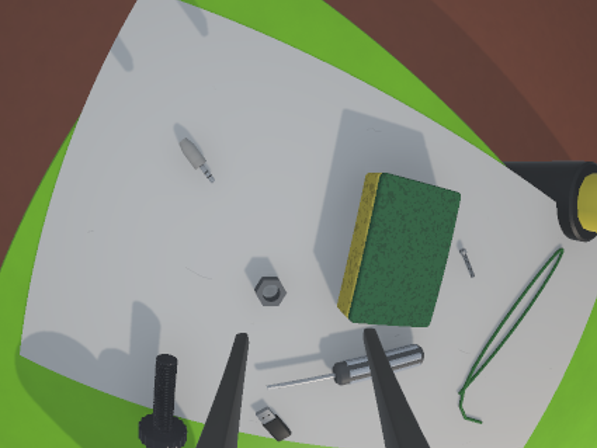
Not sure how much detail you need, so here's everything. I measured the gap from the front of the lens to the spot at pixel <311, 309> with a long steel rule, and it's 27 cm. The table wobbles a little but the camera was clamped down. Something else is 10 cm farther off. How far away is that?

37 cm

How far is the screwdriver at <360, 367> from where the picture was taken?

Approx. 26.7 cm

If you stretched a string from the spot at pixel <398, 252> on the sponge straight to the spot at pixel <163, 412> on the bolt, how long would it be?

Approx. 20.2 cm

